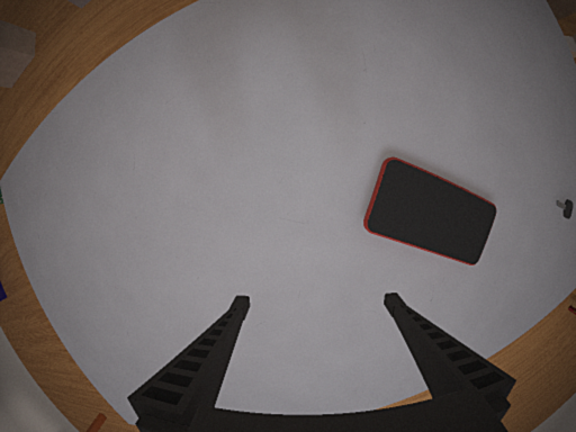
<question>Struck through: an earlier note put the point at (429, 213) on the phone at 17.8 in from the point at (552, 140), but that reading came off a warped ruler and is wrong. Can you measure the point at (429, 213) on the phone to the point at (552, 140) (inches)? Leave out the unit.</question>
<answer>9.4</answer>
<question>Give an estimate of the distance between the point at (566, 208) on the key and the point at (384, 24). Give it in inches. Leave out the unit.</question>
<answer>13.7</answer>
